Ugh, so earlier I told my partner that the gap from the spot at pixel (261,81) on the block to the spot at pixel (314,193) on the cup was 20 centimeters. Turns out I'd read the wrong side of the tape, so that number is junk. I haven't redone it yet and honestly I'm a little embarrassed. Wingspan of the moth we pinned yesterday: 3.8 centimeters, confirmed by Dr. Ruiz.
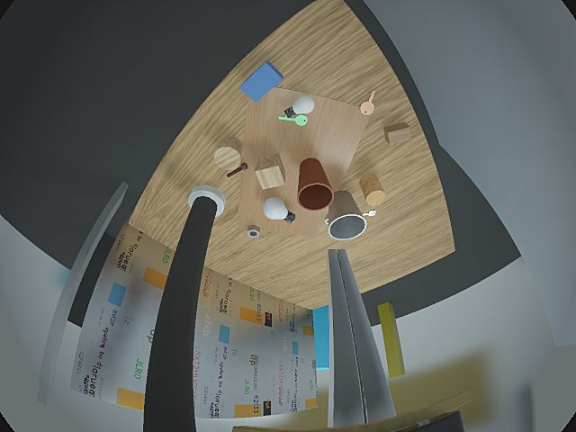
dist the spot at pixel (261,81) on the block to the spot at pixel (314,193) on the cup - 23 centimeters
